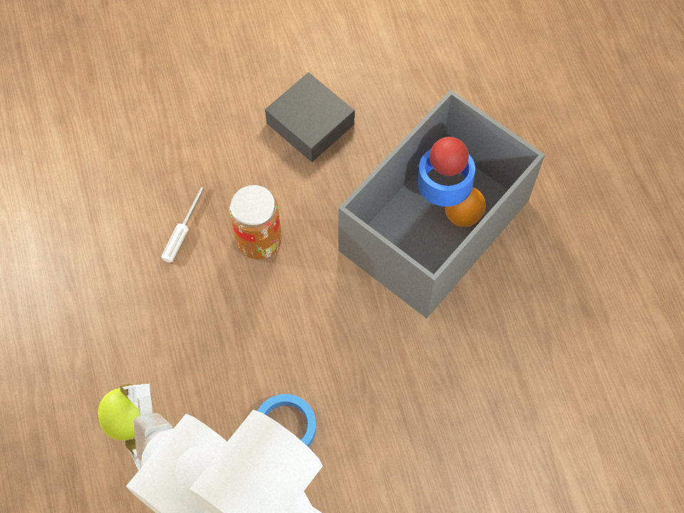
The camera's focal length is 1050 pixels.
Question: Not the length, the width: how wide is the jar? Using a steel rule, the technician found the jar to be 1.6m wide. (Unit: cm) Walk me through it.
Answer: 1.6m can't be right, so I'll go by the picture.
Distance from the camera ≈ 176.2 cm
Edge pixels: (232, 225), (279, 218)
Size in the image = √((279 − 232)² + (225 − 218)²) = 48 px
Actual size = distance from the camera × size in the image / focal length = 176.2 × 48 / 1050 = 8.1 cm
